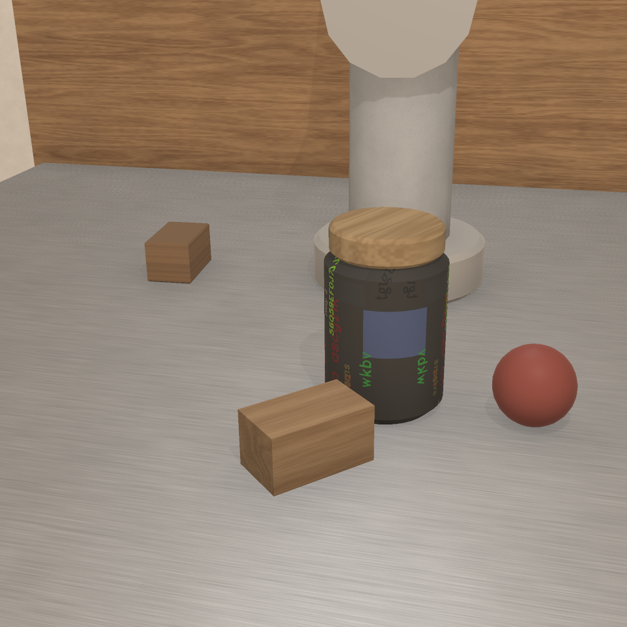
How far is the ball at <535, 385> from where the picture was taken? About 438 millimeters.
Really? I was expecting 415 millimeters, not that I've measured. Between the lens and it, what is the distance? It's 438 millimeters away.
